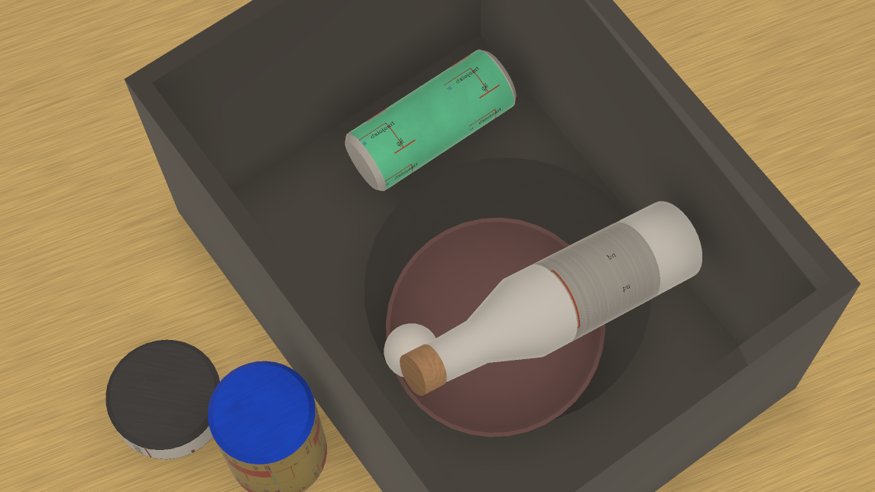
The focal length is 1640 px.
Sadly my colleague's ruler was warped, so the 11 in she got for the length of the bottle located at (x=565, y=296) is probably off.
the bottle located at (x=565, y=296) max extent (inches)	9
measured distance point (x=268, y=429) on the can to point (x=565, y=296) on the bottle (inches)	9
